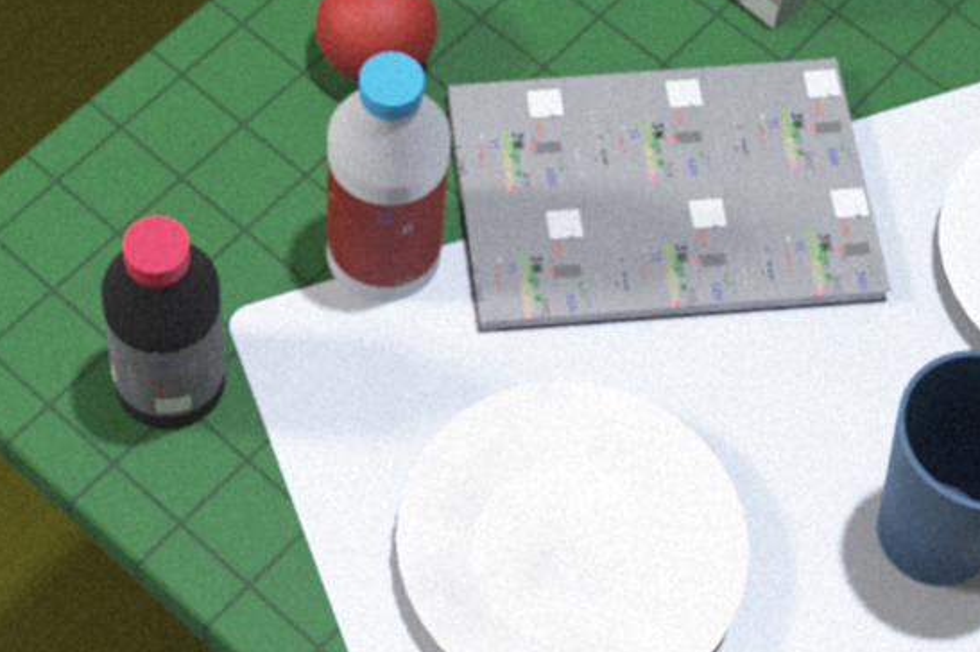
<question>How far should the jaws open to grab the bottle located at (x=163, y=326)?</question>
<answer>roughly 0.054 m</answer>
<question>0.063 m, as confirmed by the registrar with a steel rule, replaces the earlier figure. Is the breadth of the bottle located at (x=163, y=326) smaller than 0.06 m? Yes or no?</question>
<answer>no</answer>
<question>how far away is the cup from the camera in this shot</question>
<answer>roughly 1.413 m</answer>
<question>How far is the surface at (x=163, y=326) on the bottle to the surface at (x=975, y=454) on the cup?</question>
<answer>roughly 0.456 m</answer>
